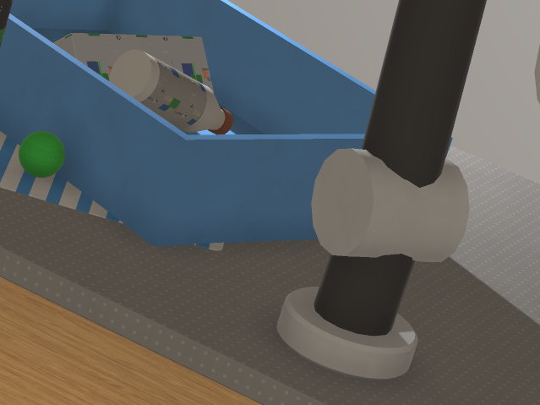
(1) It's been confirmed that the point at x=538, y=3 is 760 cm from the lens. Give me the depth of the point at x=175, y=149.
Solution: 319 cm
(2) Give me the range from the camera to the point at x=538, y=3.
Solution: 760 cm
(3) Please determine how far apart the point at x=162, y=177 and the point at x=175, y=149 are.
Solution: 5 cm
